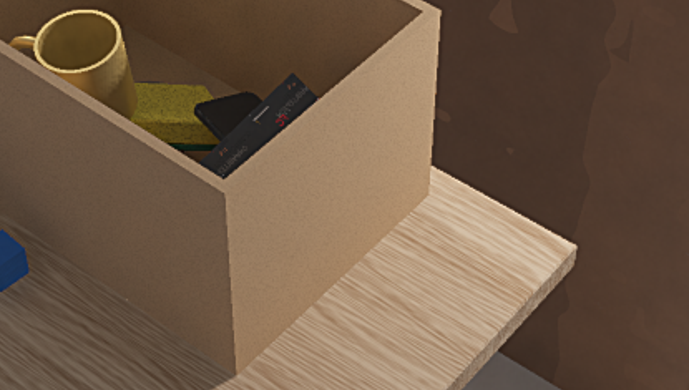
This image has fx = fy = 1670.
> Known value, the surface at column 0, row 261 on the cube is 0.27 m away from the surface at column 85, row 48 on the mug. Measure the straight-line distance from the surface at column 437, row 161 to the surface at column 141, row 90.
Roughly 1.01 m.
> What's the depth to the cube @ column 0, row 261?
Roughly 1.95 m.
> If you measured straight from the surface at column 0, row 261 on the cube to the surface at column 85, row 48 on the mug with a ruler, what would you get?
0.27 m.
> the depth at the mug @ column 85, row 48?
Roughly 1.96 m.
